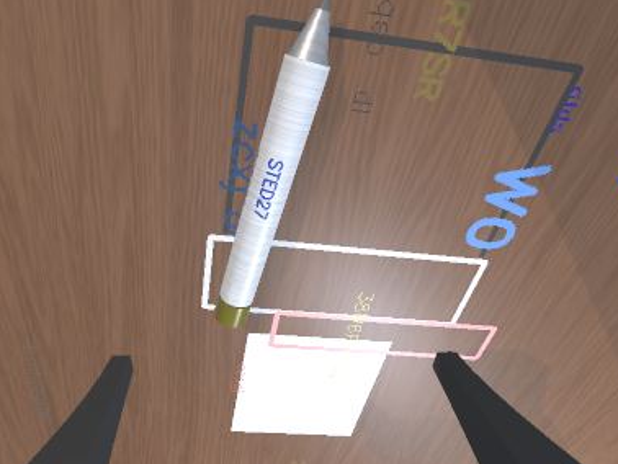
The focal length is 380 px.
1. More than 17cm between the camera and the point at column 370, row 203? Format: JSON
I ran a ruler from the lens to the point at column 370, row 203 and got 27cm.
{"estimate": true}
